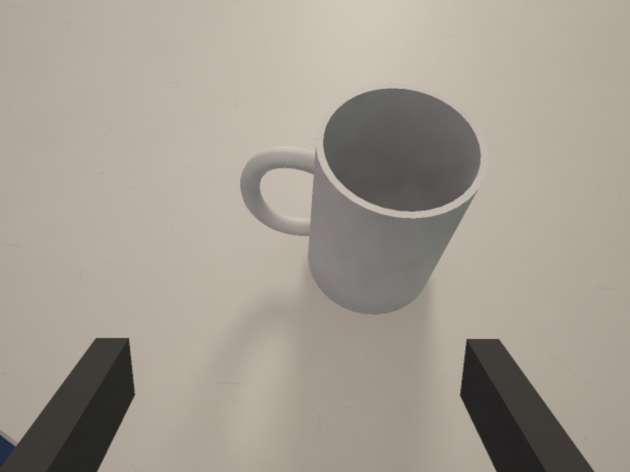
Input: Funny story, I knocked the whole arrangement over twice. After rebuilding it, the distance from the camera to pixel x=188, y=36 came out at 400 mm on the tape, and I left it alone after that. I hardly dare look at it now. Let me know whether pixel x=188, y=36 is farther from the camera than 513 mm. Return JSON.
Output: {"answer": false}
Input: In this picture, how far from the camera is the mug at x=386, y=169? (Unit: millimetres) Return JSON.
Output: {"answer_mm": 292}
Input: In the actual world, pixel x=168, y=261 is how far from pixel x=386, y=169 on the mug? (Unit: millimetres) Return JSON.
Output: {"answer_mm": 137}
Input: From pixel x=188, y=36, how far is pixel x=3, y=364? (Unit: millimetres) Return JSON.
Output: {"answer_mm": 265}
